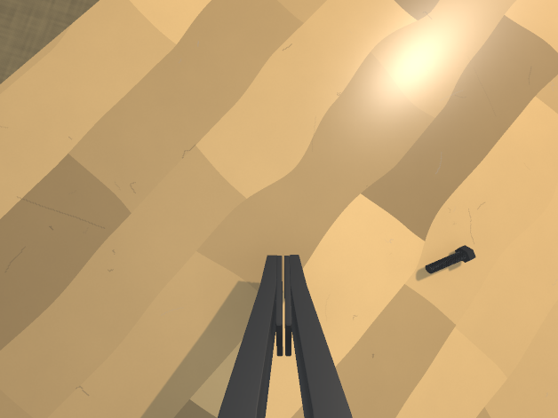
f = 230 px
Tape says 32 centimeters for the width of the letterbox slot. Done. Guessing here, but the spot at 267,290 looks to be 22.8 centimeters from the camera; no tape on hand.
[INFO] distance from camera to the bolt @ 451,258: 12.7 centimeters
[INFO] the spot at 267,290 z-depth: 9.1 centimeters
